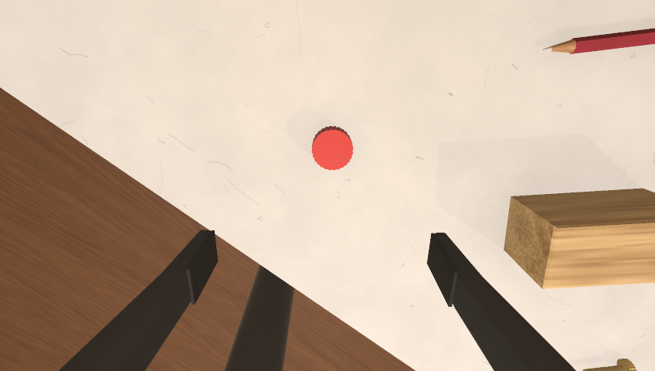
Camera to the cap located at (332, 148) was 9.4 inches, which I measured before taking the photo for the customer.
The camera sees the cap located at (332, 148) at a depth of 9.4 inches.
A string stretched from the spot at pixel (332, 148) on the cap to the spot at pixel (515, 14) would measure 6.1 inches.
